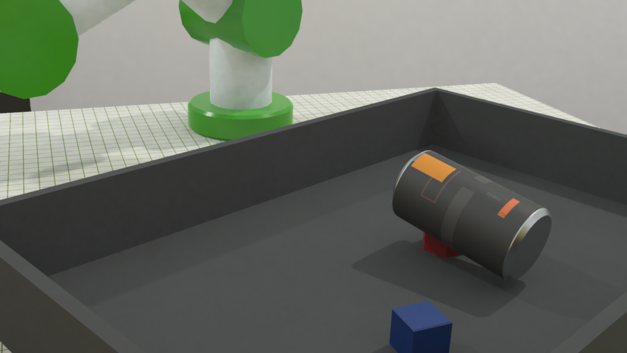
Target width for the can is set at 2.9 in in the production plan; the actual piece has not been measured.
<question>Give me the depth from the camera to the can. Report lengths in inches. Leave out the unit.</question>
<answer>23.2</answer>
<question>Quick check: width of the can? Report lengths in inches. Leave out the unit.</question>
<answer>2.5</answer>
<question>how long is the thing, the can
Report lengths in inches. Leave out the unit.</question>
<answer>5.2</answer>
